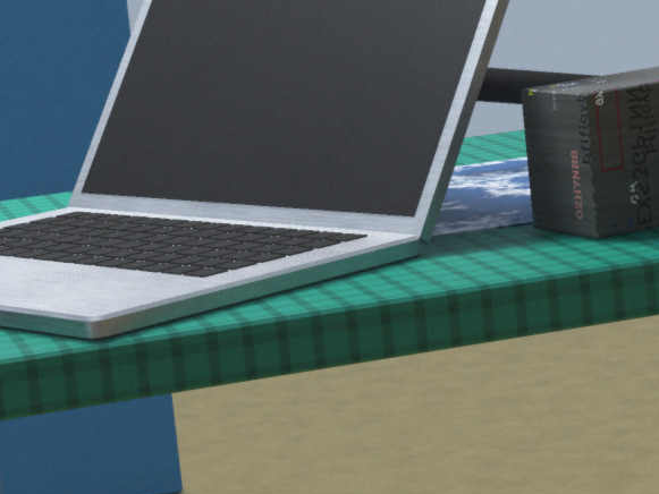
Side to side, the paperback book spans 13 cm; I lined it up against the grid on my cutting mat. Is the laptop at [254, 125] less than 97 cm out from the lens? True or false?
false
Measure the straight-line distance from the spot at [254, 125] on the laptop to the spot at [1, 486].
312 cm
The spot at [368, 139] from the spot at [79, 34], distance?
306 cm
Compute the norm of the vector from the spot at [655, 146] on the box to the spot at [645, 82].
3 cm
